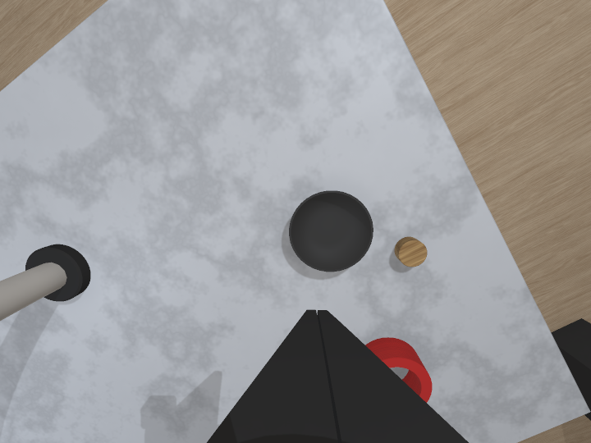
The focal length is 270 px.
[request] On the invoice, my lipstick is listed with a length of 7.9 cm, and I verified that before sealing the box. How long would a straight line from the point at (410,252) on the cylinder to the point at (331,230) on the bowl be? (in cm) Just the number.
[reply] 11.7
